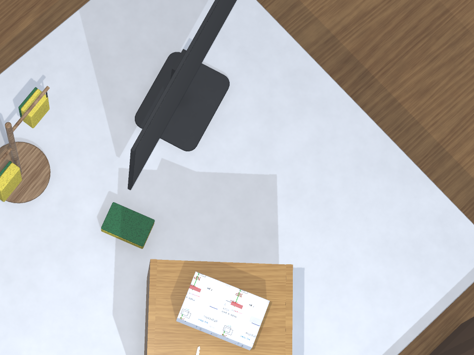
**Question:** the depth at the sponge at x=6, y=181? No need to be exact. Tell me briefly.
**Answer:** The distance from the camera to the sponge at x=6, y=181 is 3.2 meters.

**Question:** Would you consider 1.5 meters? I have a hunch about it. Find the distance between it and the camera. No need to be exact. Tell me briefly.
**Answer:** Along the camera's viewing axis, the sponge at x=6, y=181 is 3.2 meters out.

